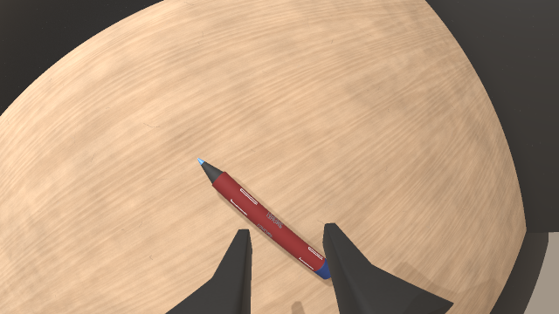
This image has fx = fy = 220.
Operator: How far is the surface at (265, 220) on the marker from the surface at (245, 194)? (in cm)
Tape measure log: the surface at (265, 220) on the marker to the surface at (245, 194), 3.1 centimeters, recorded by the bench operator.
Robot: 3.1
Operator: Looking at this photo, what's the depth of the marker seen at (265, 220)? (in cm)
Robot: 20.8
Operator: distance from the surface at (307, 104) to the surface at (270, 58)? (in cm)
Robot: 7.7
